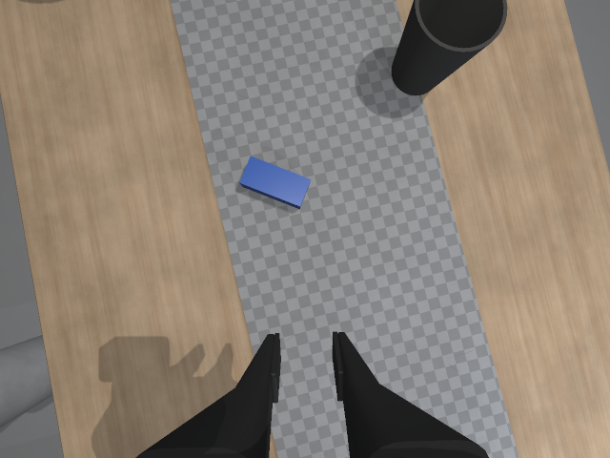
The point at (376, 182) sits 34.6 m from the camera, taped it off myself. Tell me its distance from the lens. Roughly 34.6 cm. The 34.6 m figure must have the wrong number or unit.
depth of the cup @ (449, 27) It's about 31.4 cm away.
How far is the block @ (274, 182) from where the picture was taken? Approximately 31.9 cm.
